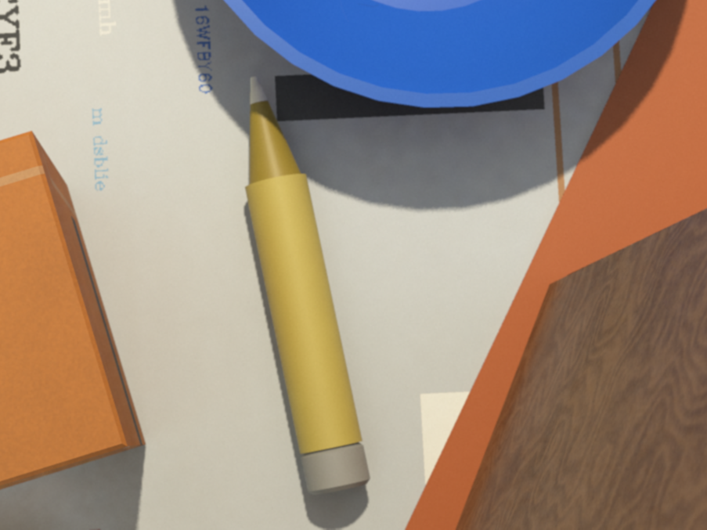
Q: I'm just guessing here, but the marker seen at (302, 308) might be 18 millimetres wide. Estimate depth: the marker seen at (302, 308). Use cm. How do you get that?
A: Actual size ~ 1.4 cm
Opposite edges: (266, 290), (327, 277)
Size in the image = sqrt((327 - 266)**2 + (290 - 277)**2) = 62 px
Focal length ~ 1920 px
Depth = focal length * actual size / size in the image = 1920 * 1.4 / 62 = 43.4 cm
